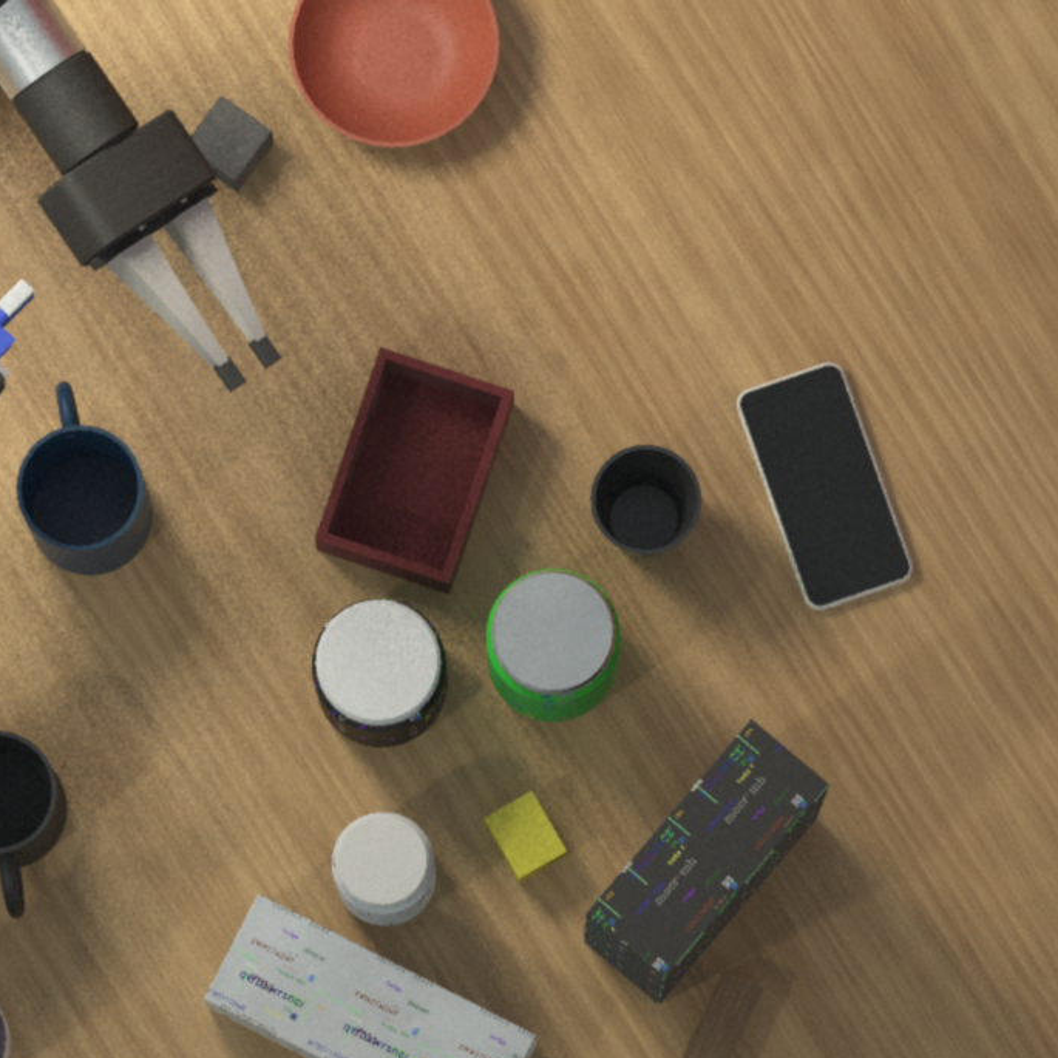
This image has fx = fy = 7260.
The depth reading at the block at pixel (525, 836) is 4.55 metres.
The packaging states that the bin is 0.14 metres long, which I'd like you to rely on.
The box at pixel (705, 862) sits 4.46 metres from the camera.
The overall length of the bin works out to 0.14 metres.
